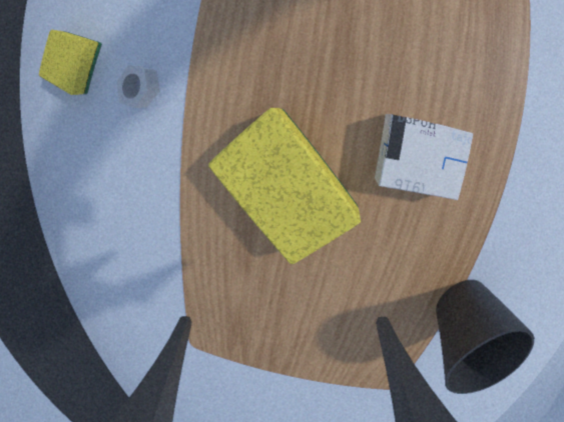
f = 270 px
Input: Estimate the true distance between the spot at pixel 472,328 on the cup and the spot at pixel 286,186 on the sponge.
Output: Approximately 19.4 cm.
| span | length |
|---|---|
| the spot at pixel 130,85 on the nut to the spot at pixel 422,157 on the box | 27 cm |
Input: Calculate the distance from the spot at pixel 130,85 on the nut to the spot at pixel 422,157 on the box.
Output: I get 27 cm.
